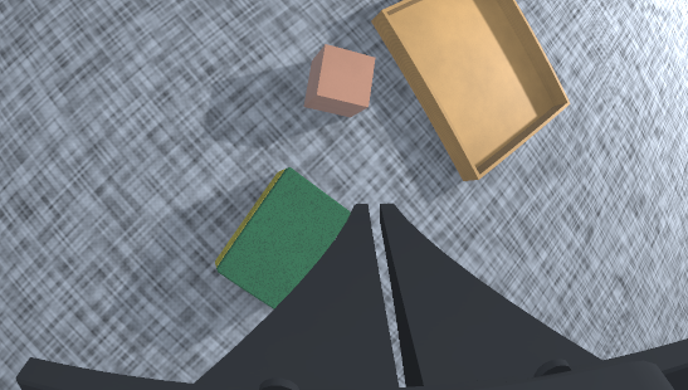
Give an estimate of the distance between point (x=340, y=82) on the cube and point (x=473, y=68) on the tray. Approx. 15.7 centimeters.
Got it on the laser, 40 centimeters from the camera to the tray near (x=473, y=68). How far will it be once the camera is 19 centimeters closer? 21 centimeters.
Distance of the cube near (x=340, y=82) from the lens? Approx. 31.6 centimeters.
